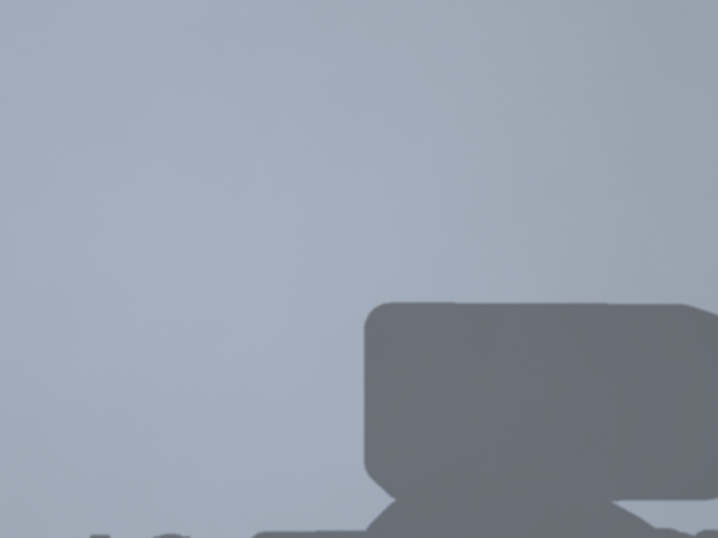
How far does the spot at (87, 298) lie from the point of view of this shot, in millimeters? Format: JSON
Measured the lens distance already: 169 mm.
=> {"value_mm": 169}
